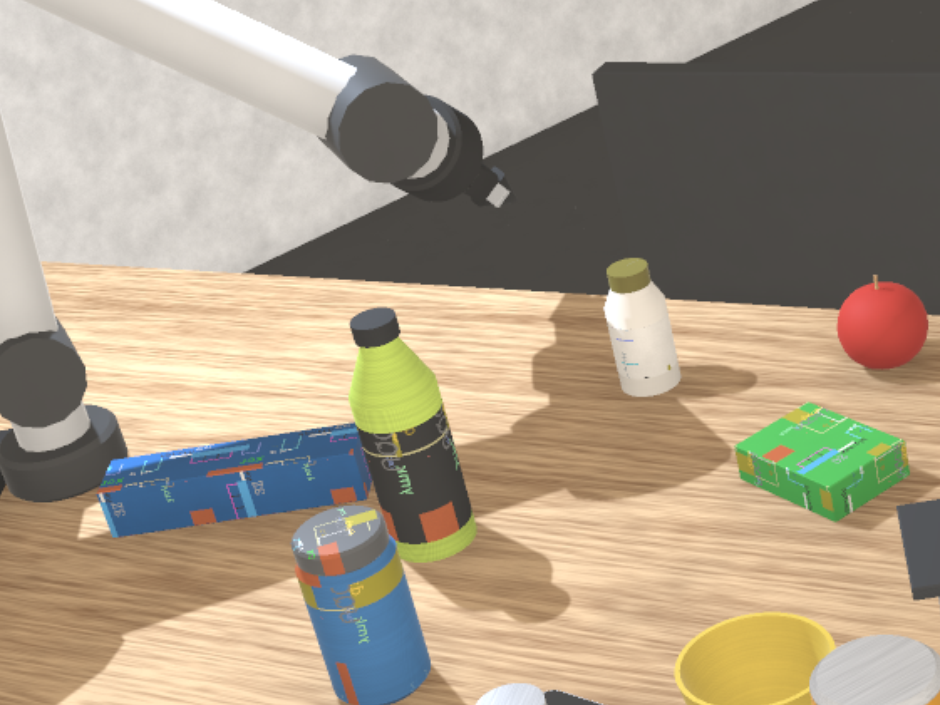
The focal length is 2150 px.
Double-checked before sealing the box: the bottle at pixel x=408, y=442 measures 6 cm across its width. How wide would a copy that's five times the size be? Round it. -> 30 cm
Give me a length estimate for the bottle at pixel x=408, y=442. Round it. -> Around 19 cm
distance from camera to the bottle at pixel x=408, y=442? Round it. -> Around 146 cm
